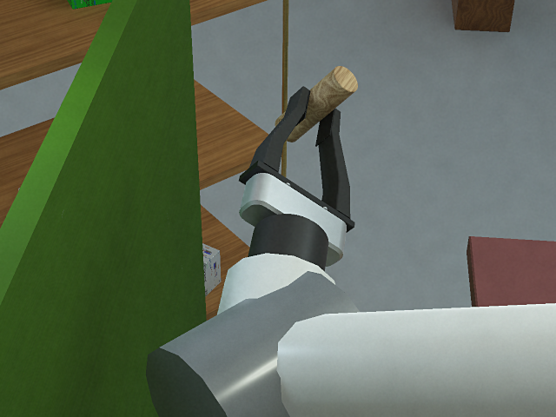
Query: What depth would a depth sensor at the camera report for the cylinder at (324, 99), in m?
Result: about 0.76 m
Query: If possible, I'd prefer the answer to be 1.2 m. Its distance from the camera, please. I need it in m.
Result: about 0.76 m
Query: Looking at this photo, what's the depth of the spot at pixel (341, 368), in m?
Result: about 0.54 m
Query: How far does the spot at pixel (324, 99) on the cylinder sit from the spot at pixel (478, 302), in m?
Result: about 0.45 m
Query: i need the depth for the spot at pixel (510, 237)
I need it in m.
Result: about 2.36 m
